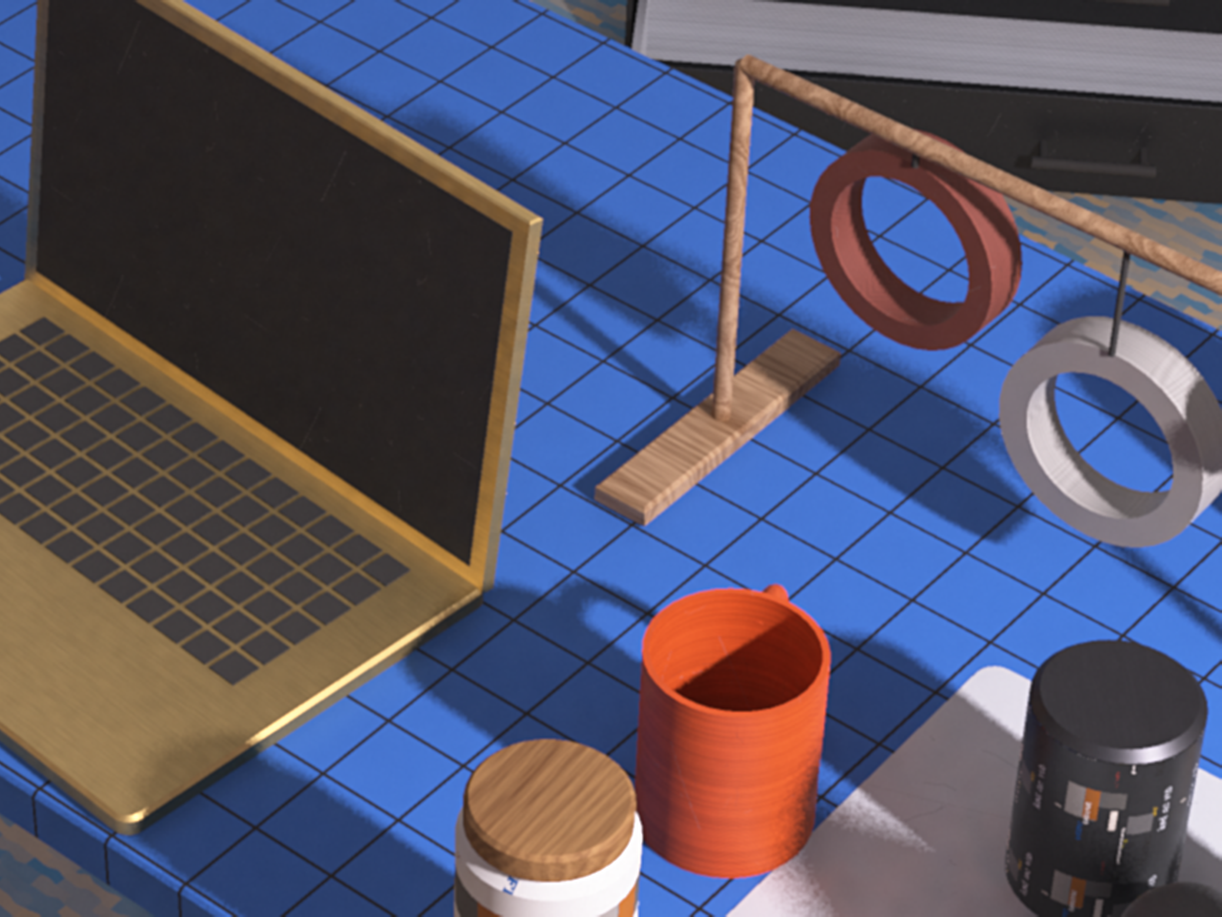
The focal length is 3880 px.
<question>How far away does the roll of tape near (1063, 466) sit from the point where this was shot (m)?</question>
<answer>The depth is 1.78 m.</answer>
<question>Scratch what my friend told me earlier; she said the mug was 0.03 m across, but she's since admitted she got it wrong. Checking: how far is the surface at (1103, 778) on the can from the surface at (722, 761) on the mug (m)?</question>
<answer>Roughly 0.16 m.</answer>
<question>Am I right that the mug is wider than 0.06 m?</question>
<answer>Yep.</answer>
